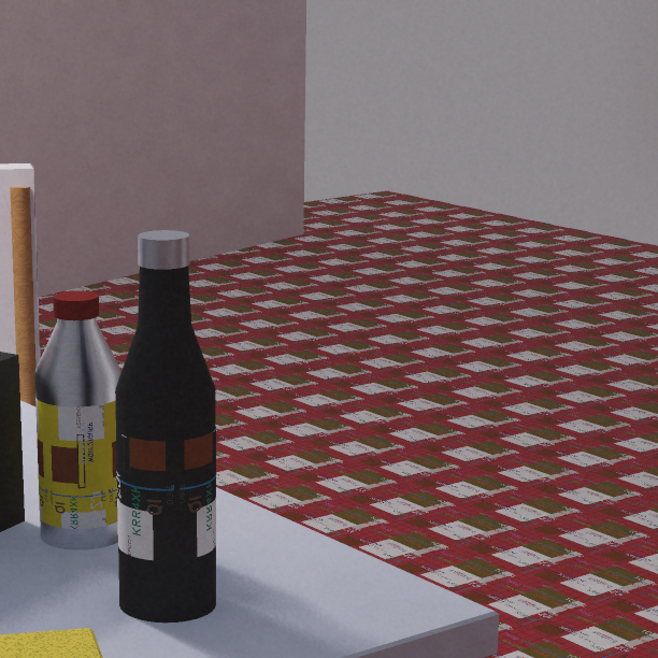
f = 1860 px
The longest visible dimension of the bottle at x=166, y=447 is 23.5 cm.
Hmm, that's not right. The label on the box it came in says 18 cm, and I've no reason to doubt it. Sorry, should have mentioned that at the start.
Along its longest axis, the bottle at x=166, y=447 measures 18 cm.
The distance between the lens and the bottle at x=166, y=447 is 83.6 cm.
